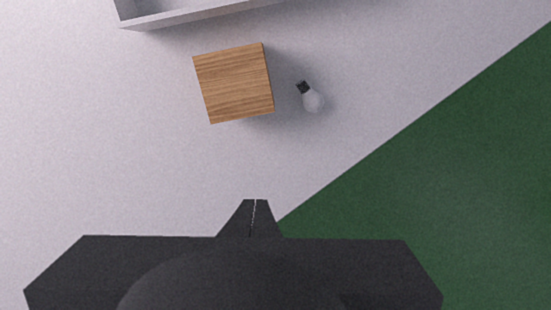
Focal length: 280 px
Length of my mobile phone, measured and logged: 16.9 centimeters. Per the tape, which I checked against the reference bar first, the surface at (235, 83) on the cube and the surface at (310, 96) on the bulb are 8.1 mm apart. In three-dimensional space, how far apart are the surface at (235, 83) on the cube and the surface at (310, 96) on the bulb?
I think there's been a mix-up: it looks like 8.1 centimeters, not 8.1 mm.
